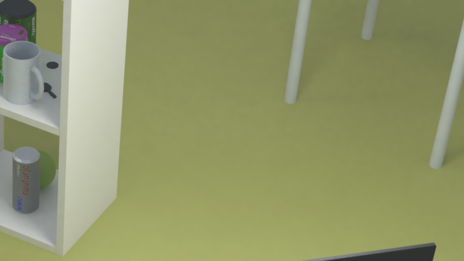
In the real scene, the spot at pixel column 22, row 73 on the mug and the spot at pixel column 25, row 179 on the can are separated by 26 cm, point to point.
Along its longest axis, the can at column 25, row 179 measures 14 cm.
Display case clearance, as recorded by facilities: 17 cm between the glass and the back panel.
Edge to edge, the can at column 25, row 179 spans 5 cm.
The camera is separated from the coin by 251 cm.
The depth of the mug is 235 cm.
